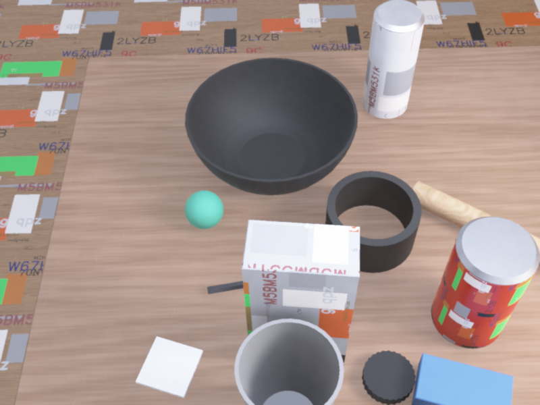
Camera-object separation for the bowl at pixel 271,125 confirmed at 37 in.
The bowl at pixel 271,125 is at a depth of 37 in.
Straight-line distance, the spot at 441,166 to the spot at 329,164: 7.5 in.
